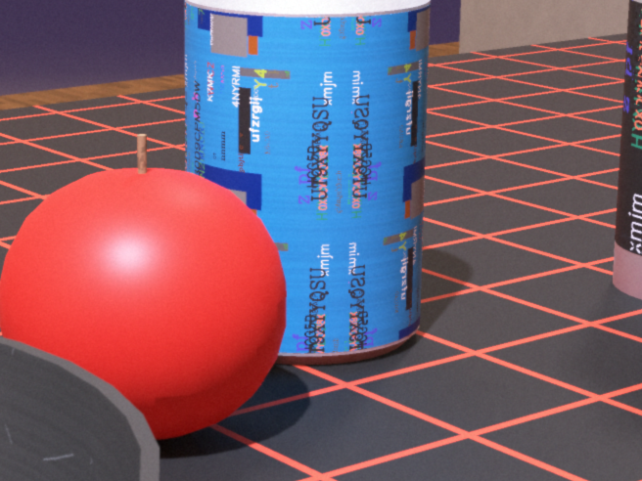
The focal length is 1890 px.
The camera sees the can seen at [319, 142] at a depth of 55 centimetres.
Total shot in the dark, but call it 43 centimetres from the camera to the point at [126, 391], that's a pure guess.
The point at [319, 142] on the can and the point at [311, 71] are 2 centimetres apart.
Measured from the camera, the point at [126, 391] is 47 centimetres away.
